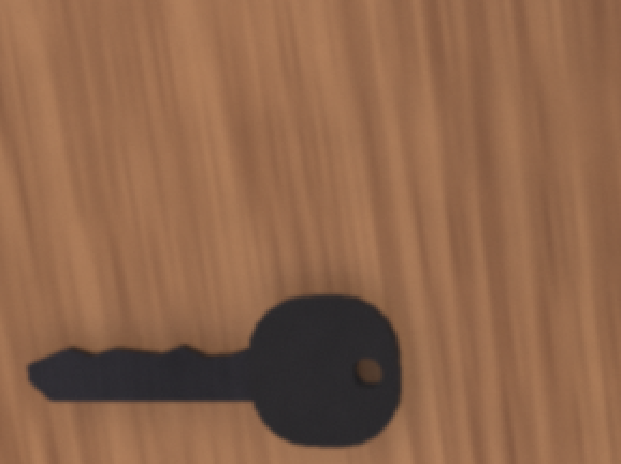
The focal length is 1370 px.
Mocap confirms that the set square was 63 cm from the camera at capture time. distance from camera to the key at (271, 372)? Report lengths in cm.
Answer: 18
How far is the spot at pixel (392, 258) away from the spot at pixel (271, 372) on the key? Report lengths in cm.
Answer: 2
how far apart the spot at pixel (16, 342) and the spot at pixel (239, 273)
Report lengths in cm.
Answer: 4
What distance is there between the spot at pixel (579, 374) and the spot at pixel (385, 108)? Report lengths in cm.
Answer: 4
